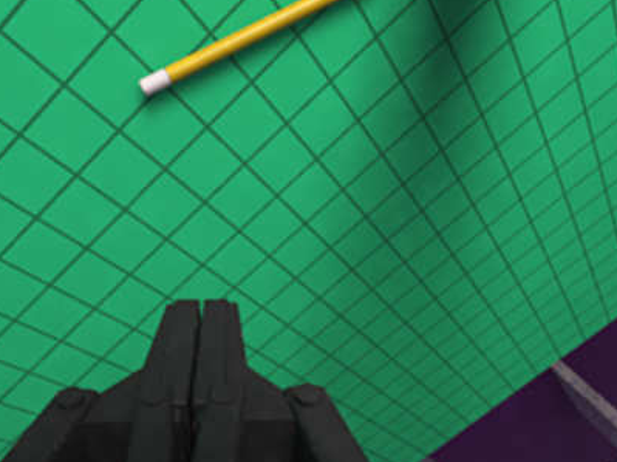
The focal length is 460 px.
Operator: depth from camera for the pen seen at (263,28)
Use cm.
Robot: 23.2
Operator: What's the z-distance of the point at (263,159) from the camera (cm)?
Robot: 28.1
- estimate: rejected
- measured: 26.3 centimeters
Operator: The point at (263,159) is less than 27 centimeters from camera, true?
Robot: yes
